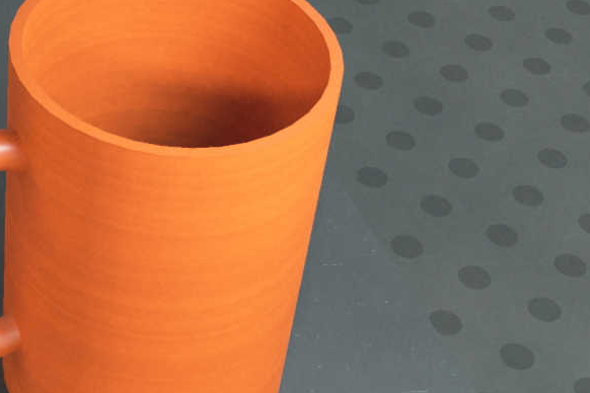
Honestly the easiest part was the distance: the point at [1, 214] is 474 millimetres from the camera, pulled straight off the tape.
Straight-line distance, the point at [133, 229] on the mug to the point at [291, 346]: 113 millimetres.
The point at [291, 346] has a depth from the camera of 450 millimetres.
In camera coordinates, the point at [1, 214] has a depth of 474 millimetres.
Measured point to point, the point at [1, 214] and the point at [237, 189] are 151 millimetres apart.
